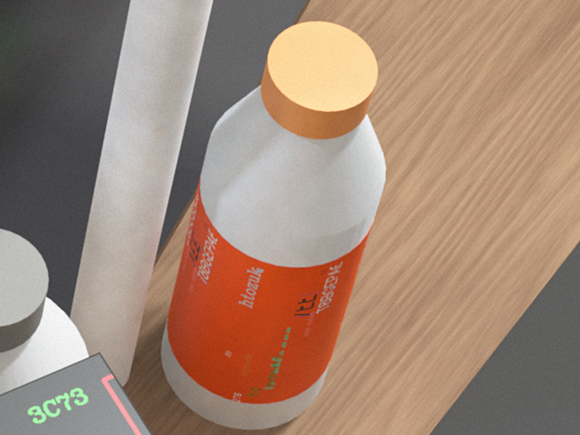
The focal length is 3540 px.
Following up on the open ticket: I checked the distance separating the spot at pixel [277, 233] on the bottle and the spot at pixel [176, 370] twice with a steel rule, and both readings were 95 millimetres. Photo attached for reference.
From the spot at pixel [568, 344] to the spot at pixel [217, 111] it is 132 millimetres.
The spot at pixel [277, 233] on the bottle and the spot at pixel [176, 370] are 95 millimetres apart.
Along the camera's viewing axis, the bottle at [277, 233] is 973 millimetres out.
